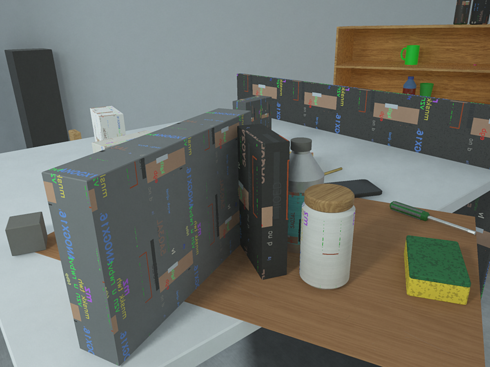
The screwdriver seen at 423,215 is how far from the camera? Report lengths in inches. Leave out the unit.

26.6

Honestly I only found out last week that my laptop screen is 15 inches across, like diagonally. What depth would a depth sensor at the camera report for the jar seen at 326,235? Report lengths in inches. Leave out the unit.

18.9

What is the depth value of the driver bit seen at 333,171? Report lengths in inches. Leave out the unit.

36

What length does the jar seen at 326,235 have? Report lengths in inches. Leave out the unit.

5.2

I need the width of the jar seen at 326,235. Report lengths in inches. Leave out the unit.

2.5

